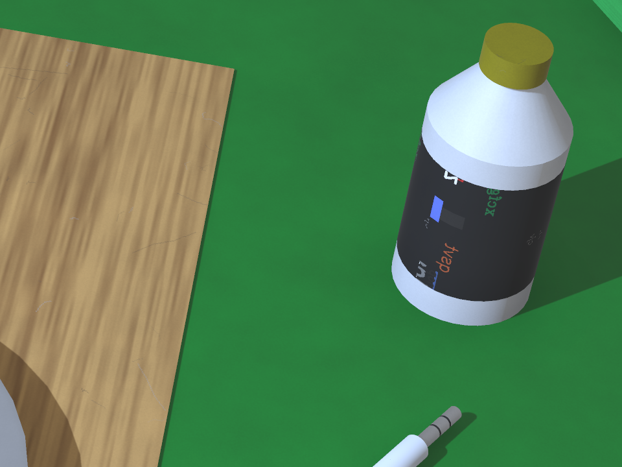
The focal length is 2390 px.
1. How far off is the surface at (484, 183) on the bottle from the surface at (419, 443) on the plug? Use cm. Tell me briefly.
Estimated: 11.6cm.
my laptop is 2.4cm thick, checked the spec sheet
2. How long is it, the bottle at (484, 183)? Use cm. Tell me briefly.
Approximately 14.2cm.
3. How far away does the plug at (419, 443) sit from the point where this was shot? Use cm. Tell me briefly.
Close to 99.9cm.
